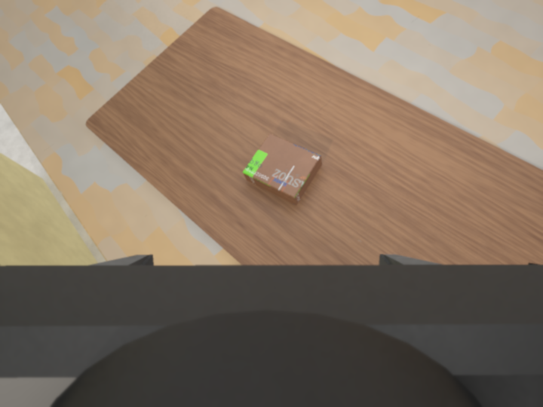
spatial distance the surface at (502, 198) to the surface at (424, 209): 76 mm
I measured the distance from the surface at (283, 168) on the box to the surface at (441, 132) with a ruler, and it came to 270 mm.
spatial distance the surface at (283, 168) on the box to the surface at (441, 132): 270 mm
